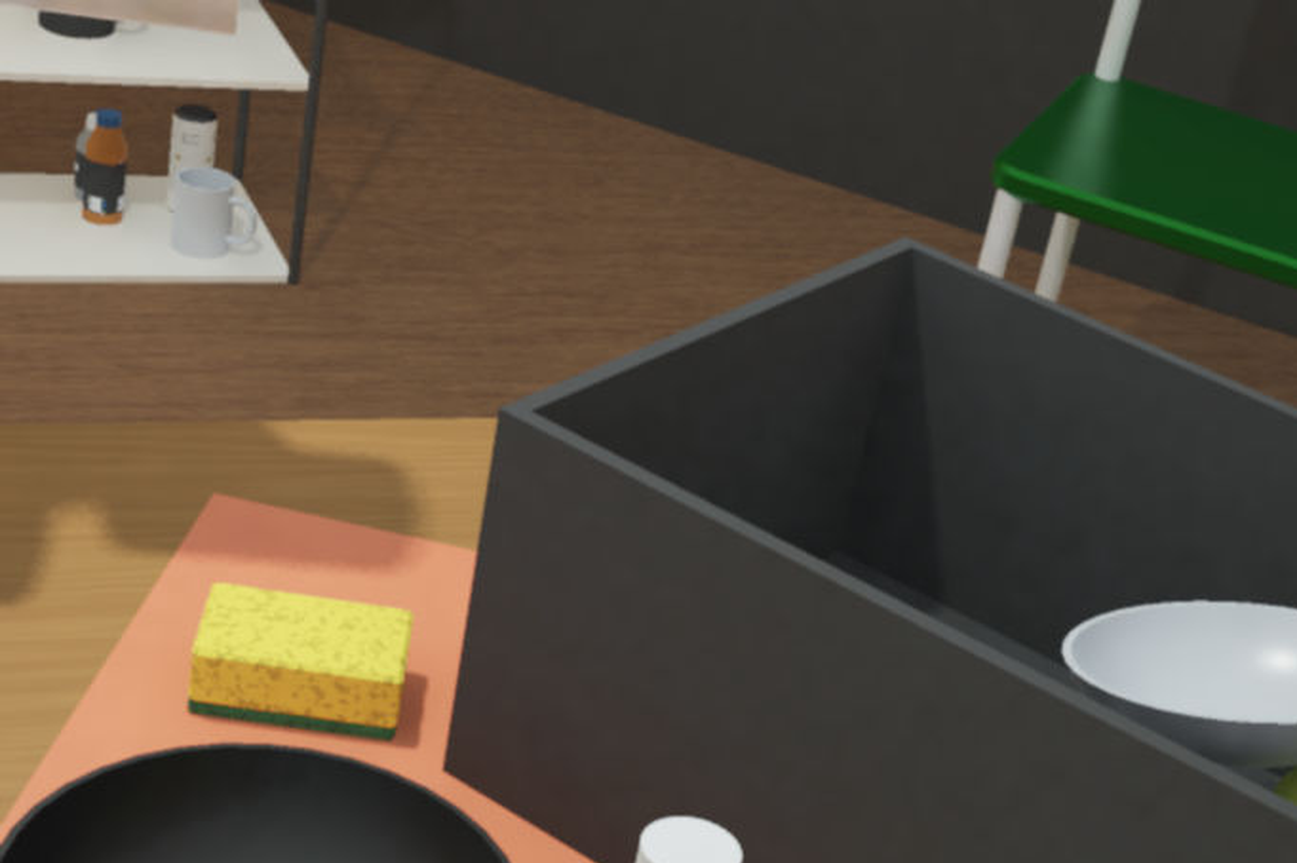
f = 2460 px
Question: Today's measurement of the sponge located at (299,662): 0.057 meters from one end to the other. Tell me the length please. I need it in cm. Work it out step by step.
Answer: True size = 5.7 cm (given)
Answer: 5.7 cm
